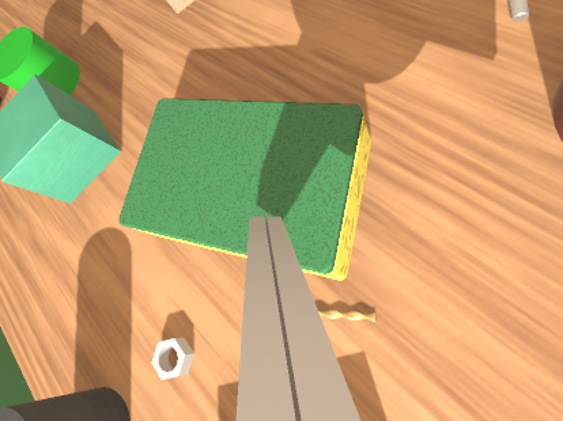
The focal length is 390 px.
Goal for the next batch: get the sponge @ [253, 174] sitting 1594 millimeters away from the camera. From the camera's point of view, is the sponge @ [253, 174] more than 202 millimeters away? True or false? False
